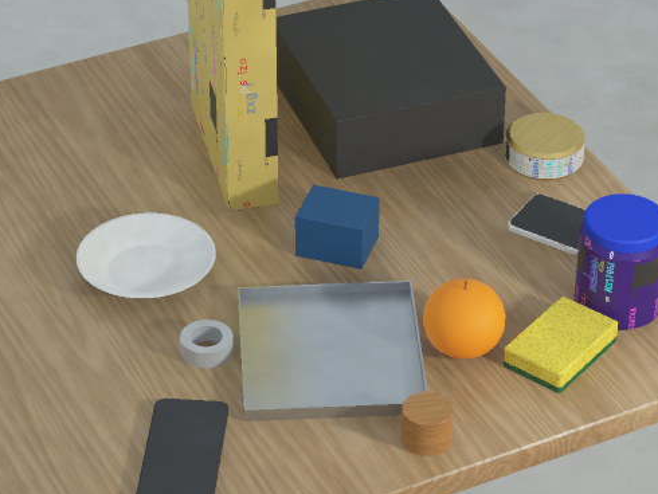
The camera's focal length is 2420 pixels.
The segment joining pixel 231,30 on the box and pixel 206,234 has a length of 0.22 m.
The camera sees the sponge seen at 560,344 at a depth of 2.34 m.
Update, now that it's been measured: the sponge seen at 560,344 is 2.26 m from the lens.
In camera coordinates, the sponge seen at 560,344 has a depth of 2.26 m.
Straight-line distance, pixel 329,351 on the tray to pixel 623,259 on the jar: 0.29 m.
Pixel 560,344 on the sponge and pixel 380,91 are 0.39 m apart.
